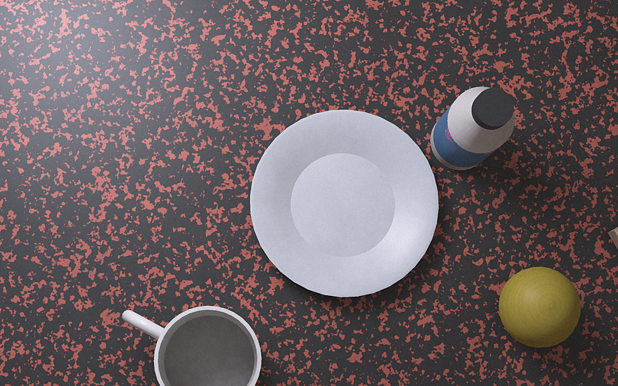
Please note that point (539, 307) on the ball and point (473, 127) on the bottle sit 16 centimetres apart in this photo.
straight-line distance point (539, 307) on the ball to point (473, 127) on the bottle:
16 centimetres
